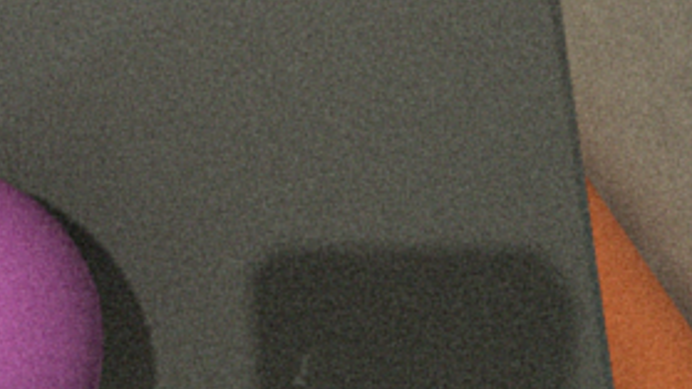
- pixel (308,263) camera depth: 0.152 meters
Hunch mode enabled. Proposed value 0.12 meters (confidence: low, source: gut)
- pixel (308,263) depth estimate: 0.152 meters
